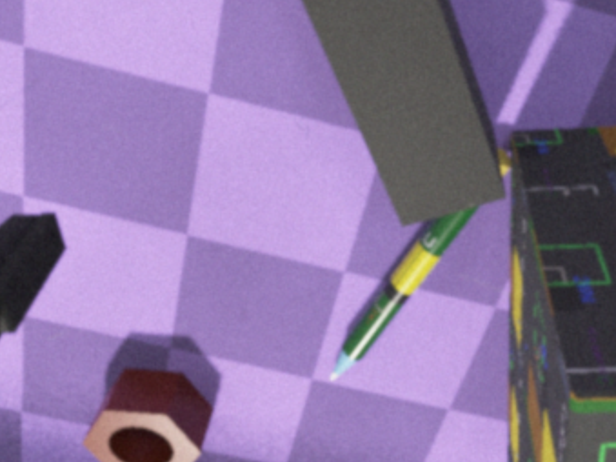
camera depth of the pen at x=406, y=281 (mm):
194
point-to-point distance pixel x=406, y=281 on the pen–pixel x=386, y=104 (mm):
69
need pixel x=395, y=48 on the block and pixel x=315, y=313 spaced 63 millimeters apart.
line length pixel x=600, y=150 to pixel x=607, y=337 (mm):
61
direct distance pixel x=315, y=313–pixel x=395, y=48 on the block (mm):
105
